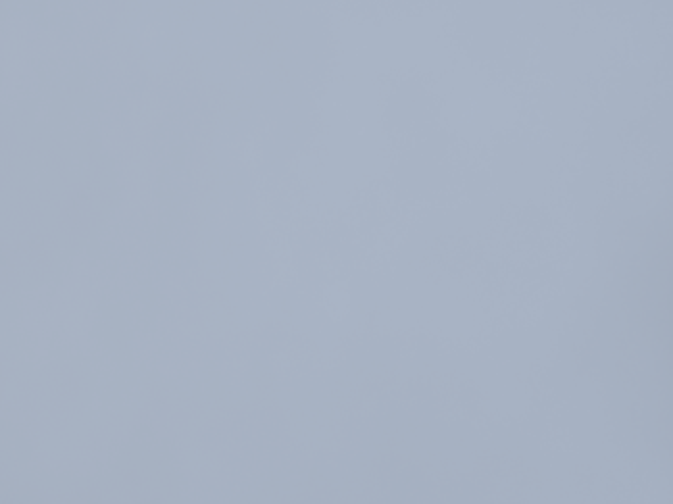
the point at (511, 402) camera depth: 0.223m
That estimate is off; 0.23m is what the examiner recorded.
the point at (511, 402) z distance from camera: 0.23m
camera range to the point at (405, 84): 0.244m
